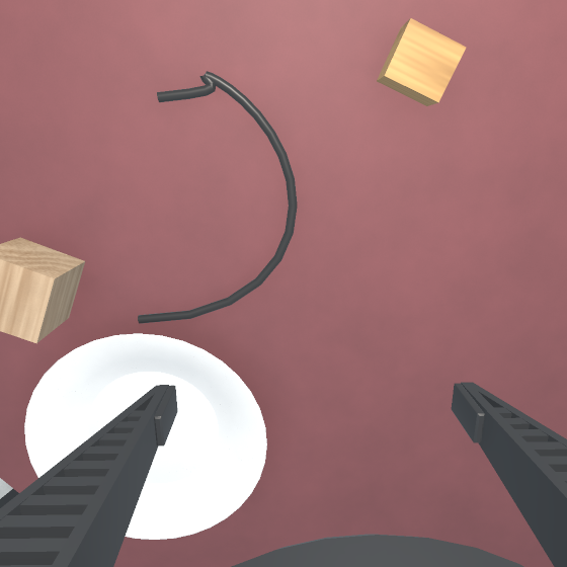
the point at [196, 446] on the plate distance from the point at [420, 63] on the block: 34 cm
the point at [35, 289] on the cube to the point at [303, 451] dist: 25 cm
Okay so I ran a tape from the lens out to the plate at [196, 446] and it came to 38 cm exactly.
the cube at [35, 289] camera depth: 29 cm
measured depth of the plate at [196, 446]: 38 cm
